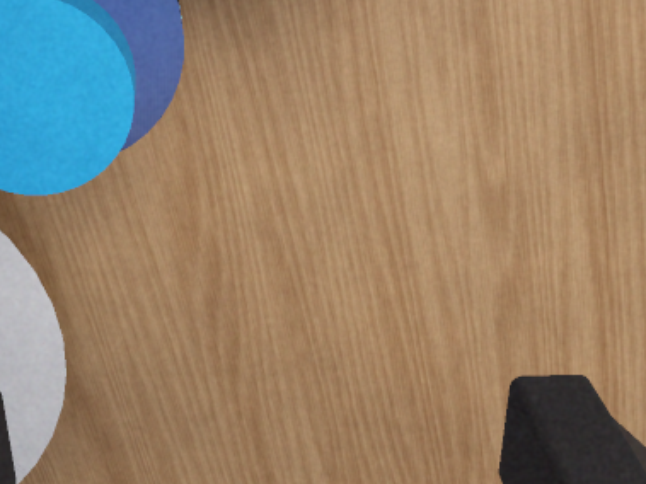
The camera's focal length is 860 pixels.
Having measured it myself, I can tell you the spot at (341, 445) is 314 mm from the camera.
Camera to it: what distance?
314 mm
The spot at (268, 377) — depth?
296 mm
